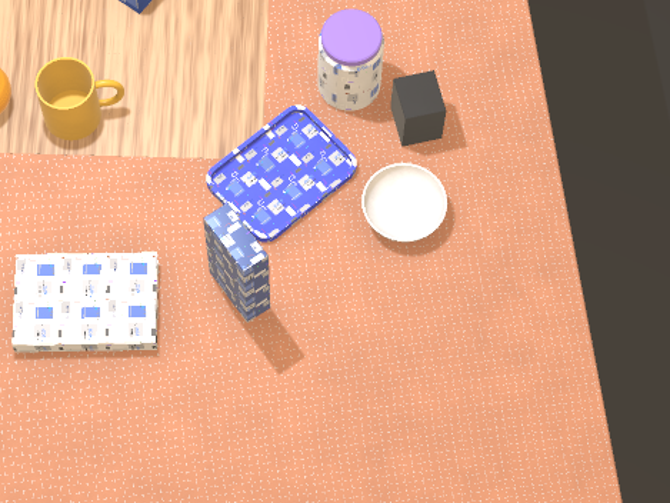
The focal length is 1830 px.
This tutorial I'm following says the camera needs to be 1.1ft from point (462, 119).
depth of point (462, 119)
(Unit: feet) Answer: 8.3ft
